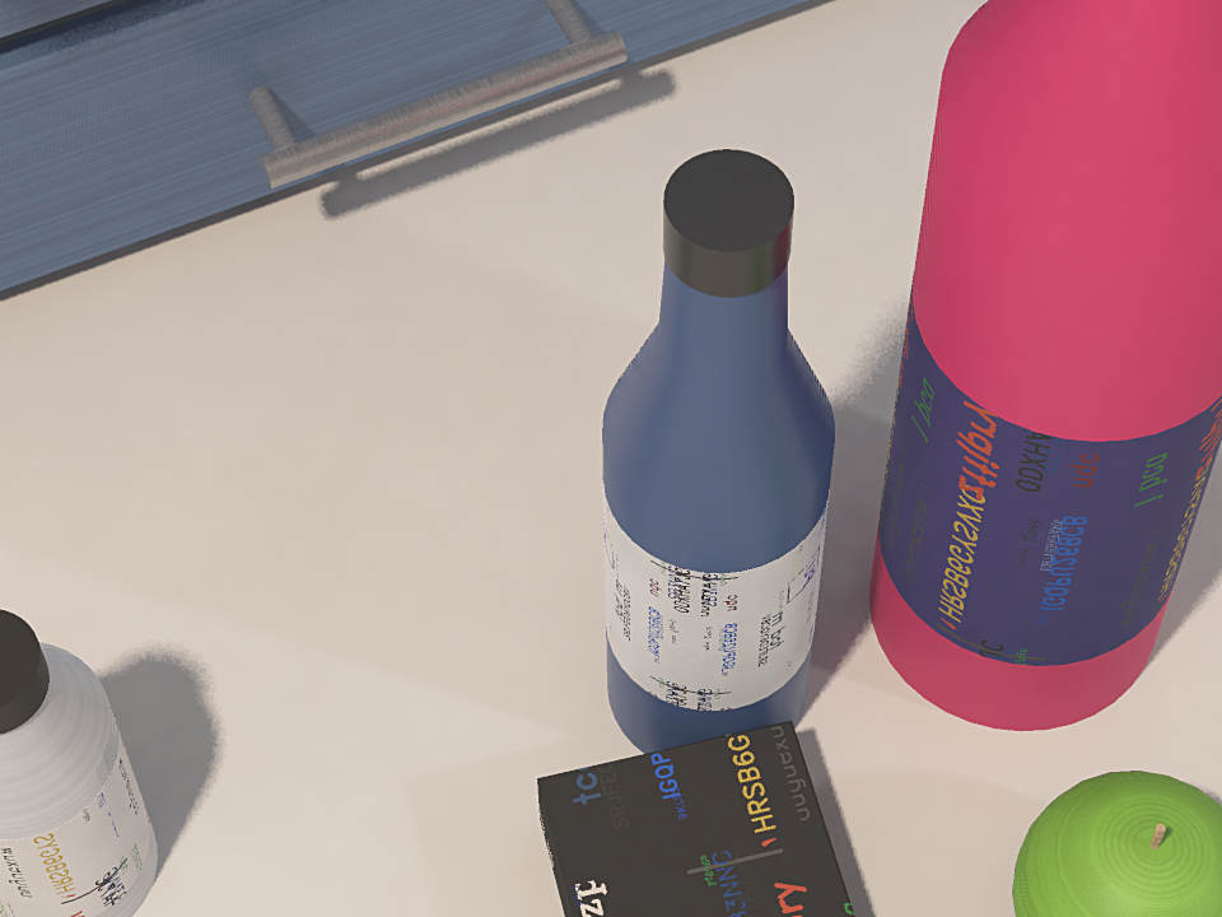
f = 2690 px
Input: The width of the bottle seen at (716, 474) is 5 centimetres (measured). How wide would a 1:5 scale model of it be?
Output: 1 centimetre.
